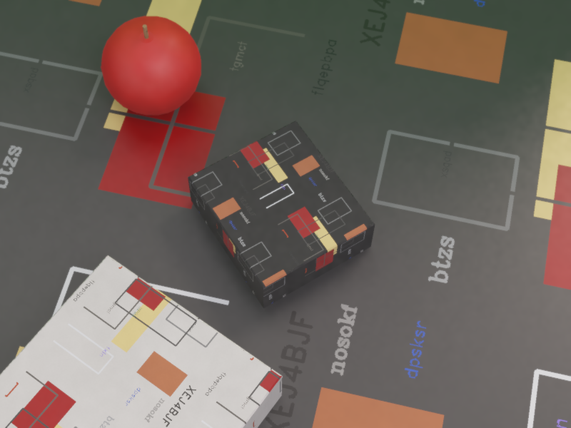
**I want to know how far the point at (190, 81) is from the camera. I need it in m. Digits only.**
0.611

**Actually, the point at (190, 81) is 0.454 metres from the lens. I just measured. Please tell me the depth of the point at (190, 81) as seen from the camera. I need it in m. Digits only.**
0.454

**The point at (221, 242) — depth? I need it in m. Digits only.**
0.439

